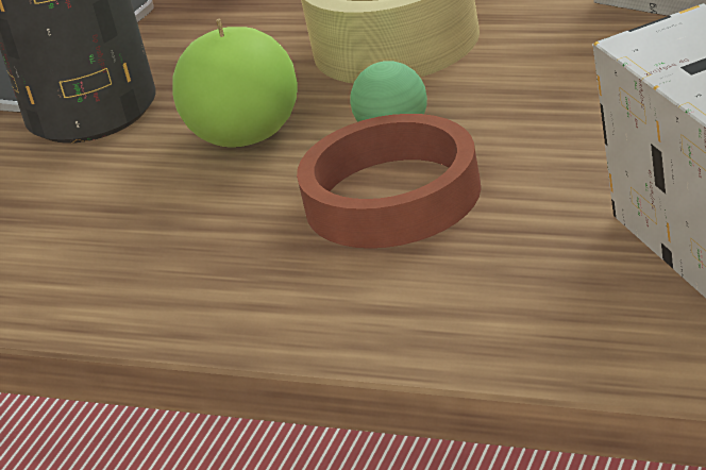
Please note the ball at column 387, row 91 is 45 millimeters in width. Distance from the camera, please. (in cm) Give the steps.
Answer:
Real size ≈ 4.5 cm (from the question)
Edges: (351, 94), (423, 84)
Apparent size = √((423 − 351)² + (94 − 84)²) = 73 px
Focal length ≈ 1720 px
Distance = focal length × real size / apparent size = 1720 × 4.5 / 73 = 106.0 cm
